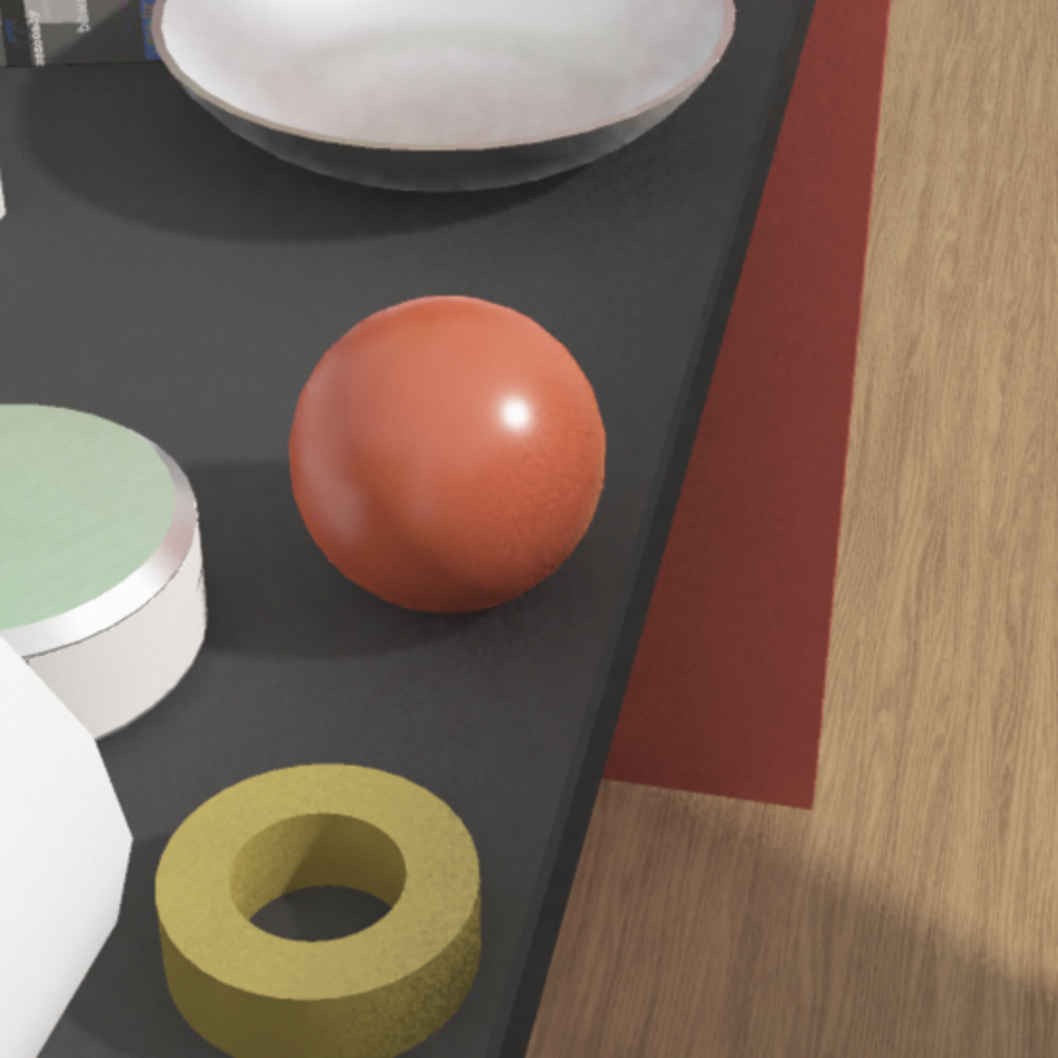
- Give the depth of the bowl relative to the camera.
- 29.1 inches.
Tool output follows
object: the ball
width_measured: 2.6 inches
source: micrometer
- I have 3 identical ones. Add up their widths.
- 7.8 inches.
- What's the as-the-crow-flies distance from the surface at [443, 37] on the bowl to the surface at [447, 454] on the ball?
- 11.4 inches.
